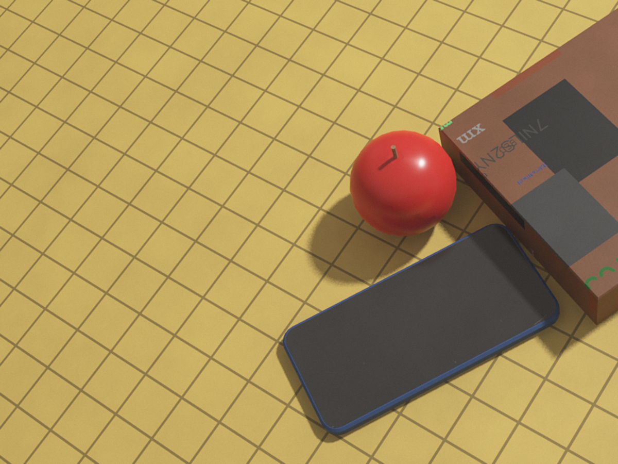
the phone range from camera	59.6cm
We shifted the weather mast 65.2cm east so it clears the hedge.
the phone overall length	14.7cm
